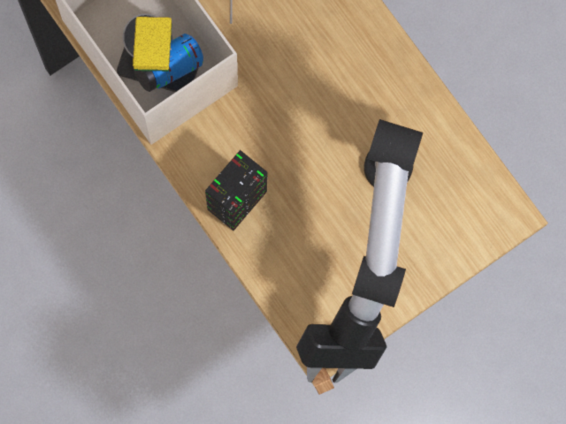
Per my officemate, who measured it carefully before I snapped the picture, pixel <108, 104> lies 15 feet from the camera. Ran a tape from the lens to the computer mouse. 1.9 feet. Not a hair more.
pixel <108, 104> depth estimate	15 feet
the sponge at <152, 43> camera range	11.4 feet
